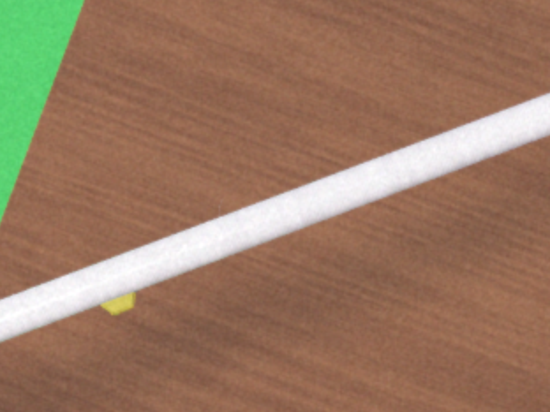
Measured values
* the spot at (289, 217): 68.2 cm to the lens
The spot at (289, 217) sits 68.2 cm from the camera.
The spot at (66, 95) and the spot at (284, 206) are 23.1 cm apart.
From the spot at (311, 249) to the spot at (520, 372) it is 6.3 cm.
